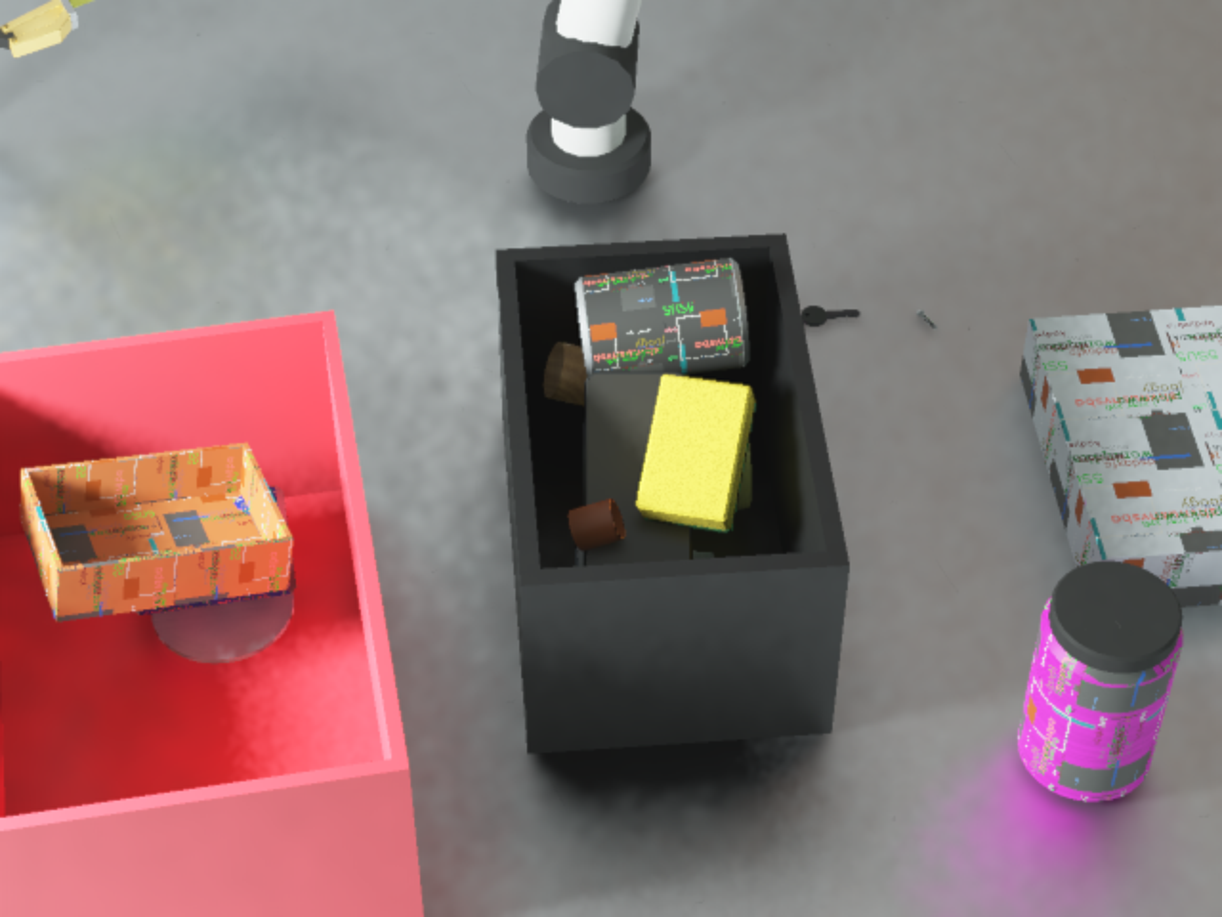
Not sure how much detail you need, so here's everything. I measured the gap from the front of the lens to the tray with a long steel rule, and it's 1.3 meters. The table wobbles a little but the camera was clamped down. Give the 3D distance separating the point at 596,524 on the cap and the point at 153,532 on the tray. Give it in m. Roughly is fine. 0.2 meters
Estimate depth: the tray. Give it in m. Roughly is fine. 1.3 meters
